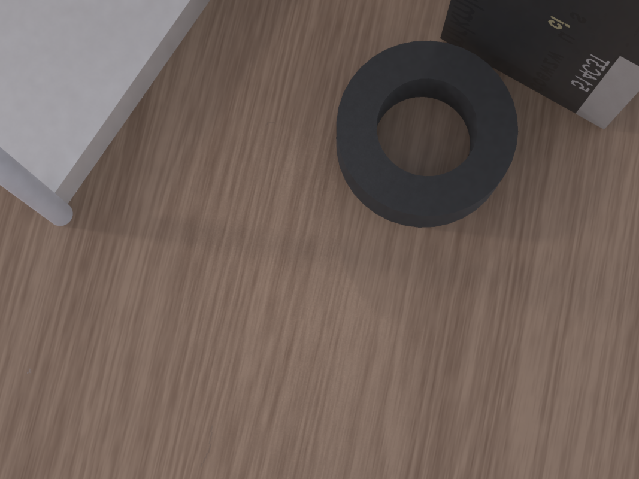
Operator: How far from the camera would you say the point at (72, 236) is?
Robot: roughly 34.6cm
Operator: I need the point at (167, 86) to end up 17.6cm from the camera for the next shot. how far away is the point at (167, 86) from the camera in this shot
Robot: roughly 35.5cm
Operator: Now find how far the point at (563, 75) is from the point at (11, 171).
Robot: roughly 16.9cm
